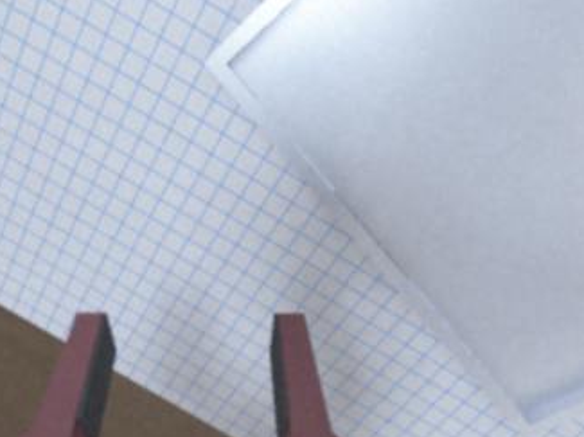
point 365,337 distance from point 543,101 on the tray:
132 mm
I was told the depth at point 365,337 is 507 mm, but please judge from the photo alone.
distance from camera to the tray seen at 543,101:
198 mm
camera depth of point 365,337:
241 mm
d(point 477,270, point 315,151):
94 mm
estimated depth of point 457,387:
251 mm
